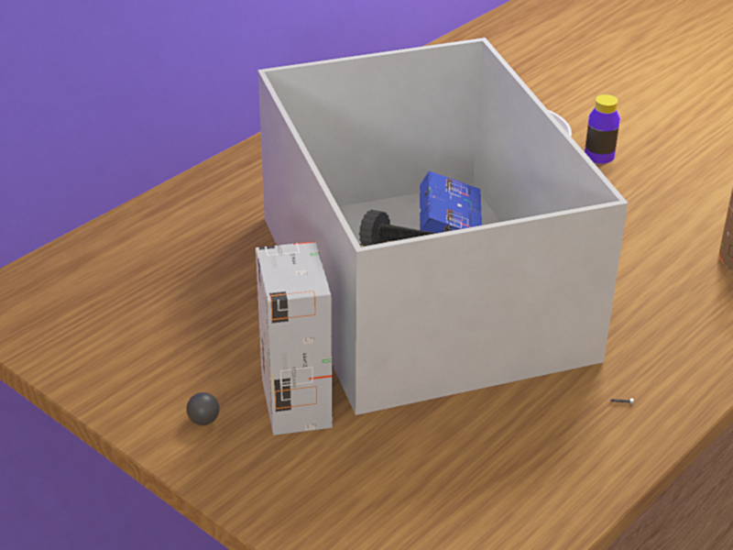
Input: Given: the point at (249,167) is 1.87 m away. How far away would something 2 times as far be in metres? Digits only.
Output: 3.74
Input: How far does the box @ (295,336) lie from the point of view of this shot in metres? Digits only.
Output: 1.36
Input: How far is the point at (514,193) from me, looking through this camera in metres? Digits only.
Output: 1.7
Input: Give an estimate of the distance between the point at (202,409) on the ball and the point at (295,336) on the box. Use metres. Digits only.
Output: 0.14
